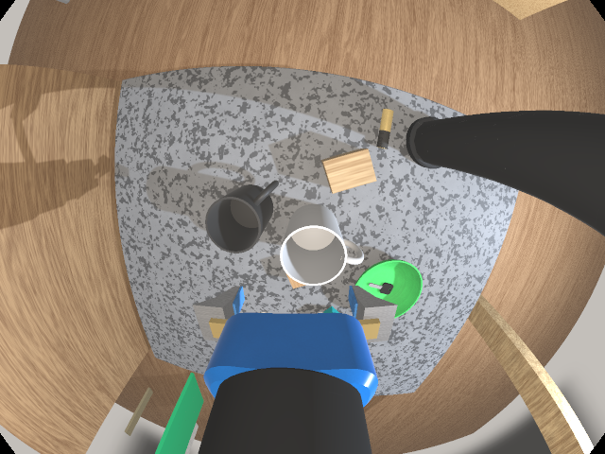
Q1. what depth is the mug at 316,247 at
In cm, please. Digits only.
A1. 40.3

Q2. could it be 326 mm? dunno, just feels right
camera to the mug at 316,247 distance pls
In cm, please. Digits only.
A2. 40.3

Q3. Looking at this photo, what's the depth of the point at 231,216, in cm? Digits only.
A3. 38.3

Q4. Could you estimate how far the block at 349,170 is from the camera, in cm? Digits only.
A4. 30.7

